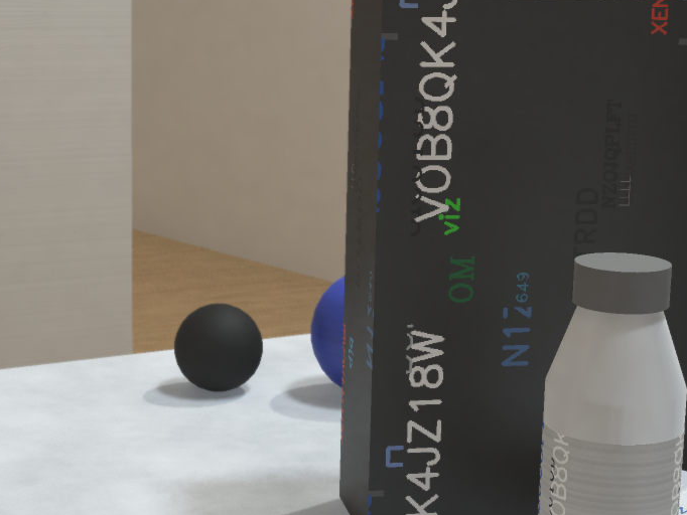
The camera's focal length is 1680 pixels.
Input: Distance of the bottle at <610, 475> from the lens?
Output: about 50.6 cm
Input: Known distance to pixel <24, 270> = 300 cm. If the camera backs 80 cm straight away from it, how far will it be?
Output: 380 cm
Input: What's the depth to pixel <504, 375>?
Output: about 63.1 cm
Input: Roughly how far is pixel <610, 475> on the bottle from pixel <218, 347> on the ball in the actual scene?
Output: about 33.4 cm
